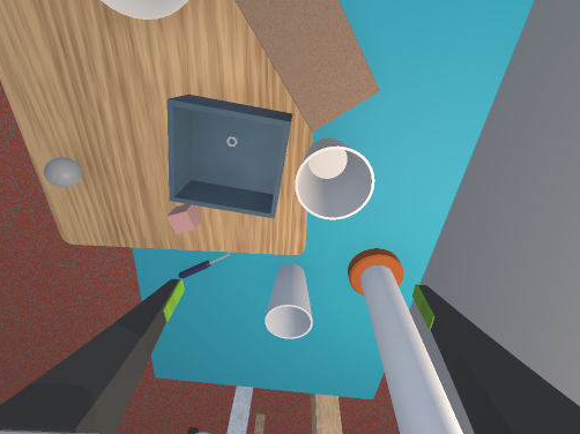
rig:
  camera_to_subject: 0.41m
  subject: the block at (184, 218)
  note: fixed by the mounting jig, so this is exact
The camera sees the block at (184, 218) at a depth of 0.41m.
